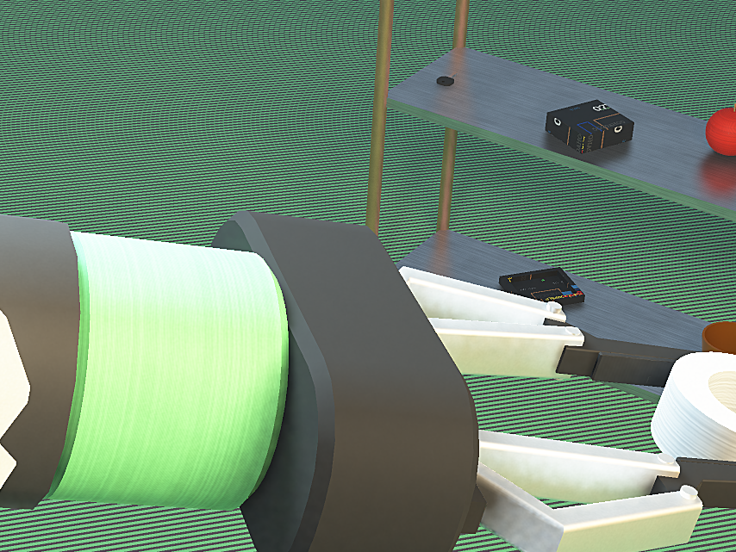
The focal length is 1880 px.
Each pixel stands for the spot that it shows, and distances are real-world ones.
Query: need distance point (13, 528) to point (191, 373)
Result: around 1769mm
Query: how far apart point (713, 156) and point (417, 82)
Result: around 411mm
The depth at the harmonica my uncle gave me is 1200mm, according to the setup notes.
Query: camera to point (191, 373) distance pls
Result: around 452mm
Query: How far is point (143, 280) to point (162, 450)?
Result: around 42mm
